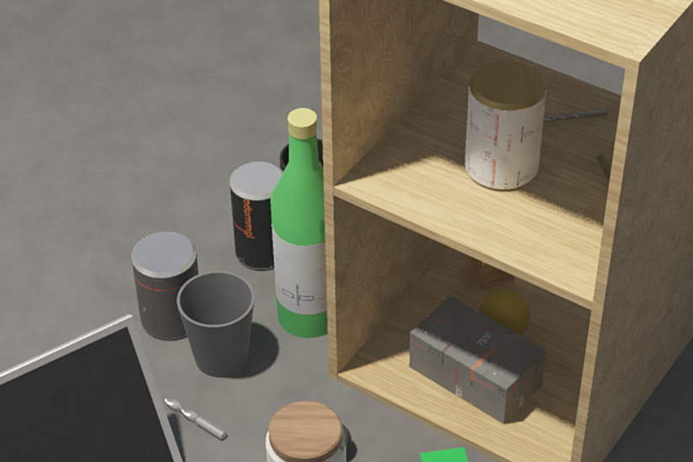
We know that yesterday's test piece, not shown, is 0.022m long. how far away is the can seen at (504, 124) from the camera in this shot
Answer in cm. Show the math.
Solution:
Actual size ≈ 12.7 cm
Edge pixels: (502, 189), (509, 60)
Apparent size = sqrt((509 - 502)^2 + (189 - 60)^2) = 129 px
Focal length ≈ 1690 px
Distance from the camera = focal length * actual size / apparent size = 1690 * 12.7 / 129 = 166.4 cm
